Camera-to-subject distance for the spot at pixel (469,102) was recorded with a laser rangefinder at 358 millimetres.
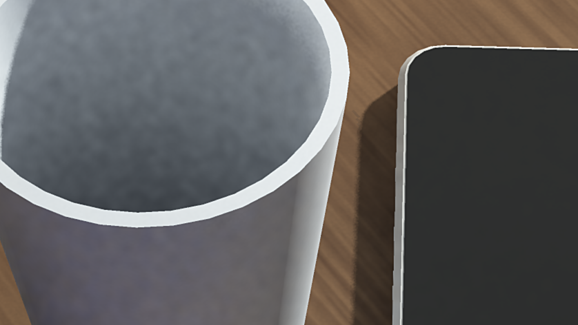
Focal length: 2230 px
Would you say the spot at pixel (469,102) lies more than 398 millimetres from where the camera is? no
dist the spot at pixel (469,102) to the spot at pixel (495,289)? I get 37 millimetres.
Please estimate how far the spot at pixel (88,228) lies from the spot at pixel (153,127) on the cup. It comes to 53 millimetres.
